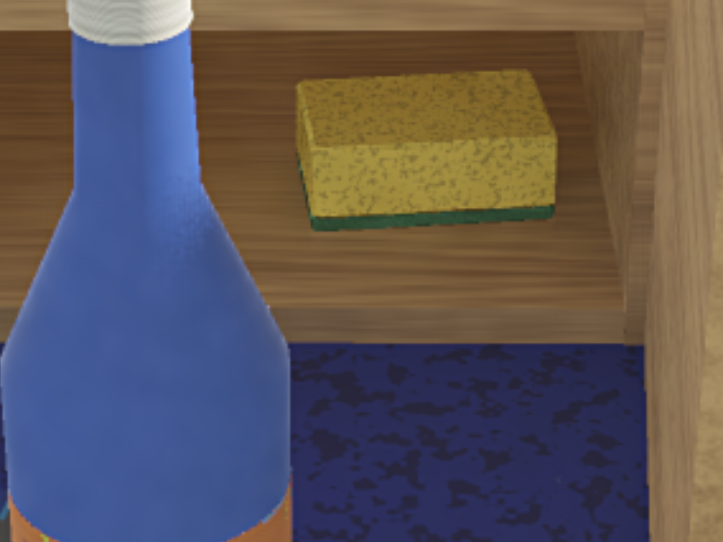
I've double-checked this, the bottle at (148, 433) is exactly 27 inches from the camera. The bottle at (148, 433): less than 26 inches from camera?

No

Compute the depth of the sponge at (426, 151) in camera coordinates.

45.1 inches

